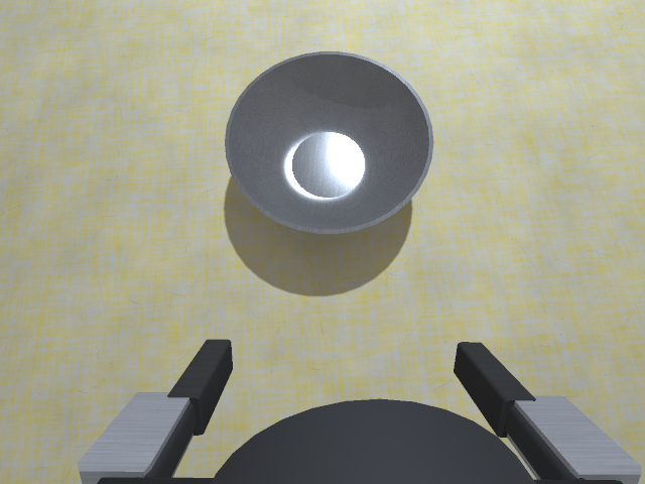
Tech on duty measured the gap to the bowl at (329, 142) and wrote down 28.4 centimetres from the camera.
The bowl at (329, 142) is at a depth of 28.4 centimetres.
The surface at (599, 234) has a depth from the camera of 26 centimetres.
